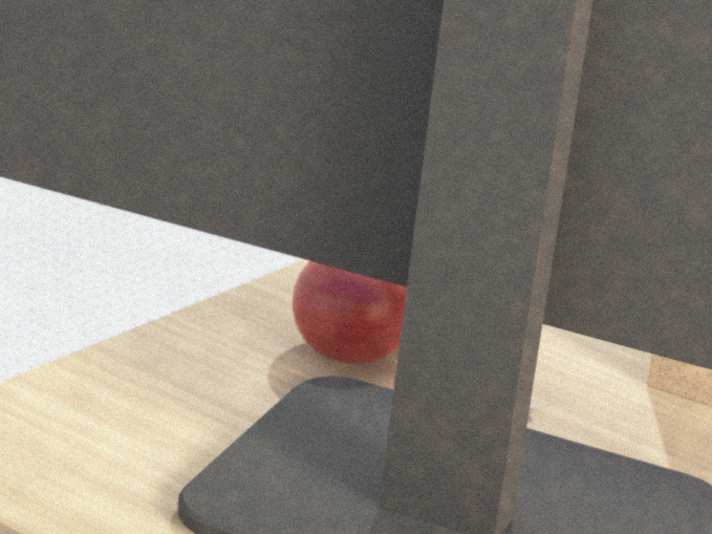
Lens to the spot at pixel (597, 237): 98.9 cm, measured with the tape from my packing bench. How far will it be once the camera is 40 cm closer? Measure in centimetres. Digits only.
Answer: 58.9
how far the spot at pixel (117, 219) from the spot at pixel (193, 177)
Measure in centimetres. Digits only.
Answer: 185.7
